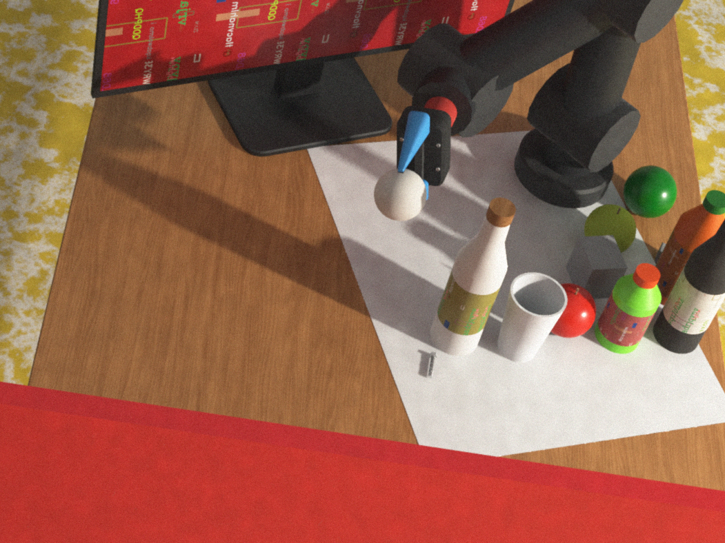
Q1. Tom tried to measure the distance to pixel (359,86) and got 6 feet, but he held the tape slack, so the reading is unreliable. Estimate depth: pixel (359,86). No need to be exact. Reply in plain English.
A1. Along the camera's viewing axis, pixel (359,86) is 7 feet out.

